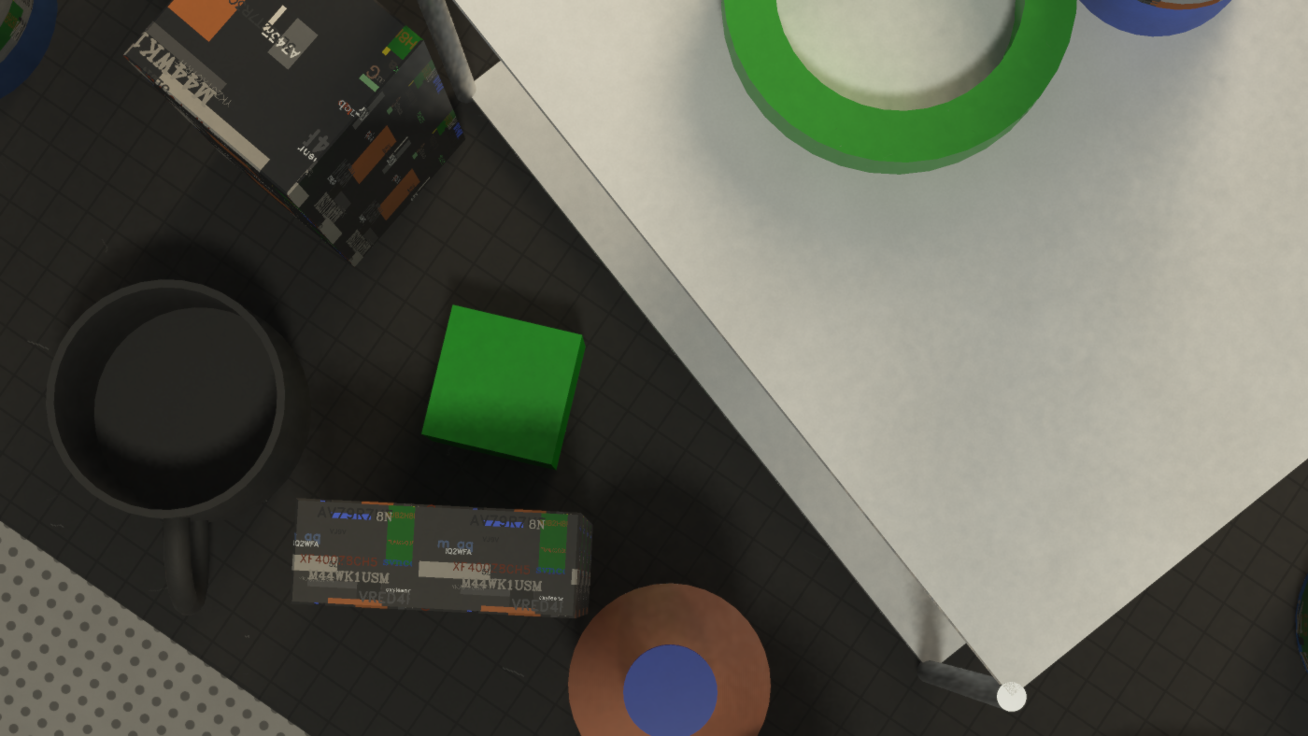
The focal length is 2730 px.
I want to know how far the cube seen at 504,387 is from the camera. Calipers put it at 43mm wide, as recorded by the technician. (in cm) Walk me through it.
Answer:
Actual size: about 4.3 cm (given)
Edge pixels: (436, 371), (571, 403)
Size in the image = sqrt((571 - 436)^2 + (403 - 371)^2) = 139 px
Depth = focal length * actual size / size in the image = 2730 * 4.3 / 139 = 84.5 cm
